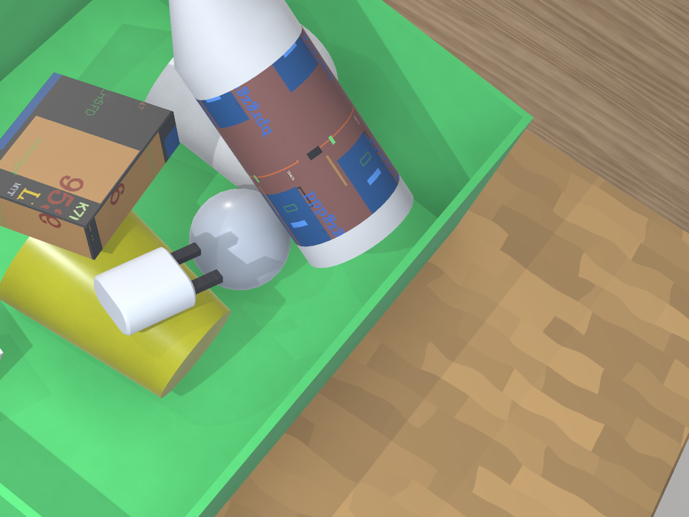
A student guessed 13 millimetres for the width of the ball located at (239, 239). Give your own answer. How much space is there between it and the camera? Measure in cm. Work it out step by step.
Real span ≈ 5.2 cm
Opposite edges: (198, 267), (275, 214)
Span in the image = √((275 − 198)² + (267 − 214)²) = 93 px
Focal length ≈ 2050 px
Depth = focal length × real span / span in the image = 2050 × 5.2 / 93 = 114.6 cm
